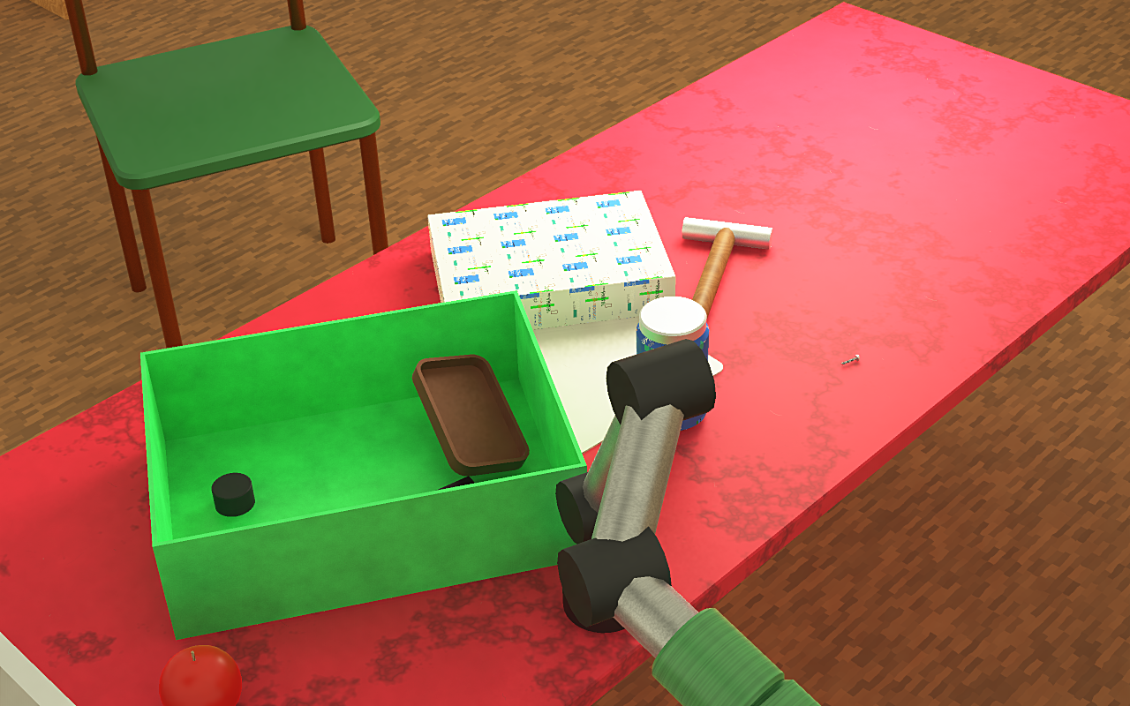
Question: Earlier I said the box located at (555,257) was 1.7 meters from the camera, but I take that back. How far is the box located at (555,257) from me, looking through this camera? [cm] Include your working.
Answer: Real size ~ 27.2 cm
Edge pixels: (436, 277), (664, 251)
Size in pixels = sqrt((664 - 436)**2 + (277 - 251)**2) = 229 px
Focal length ~ 1620 px
Depth = focal length * real size / size in pixels = 1620 * 27.2 / 229 = 192.4 cm
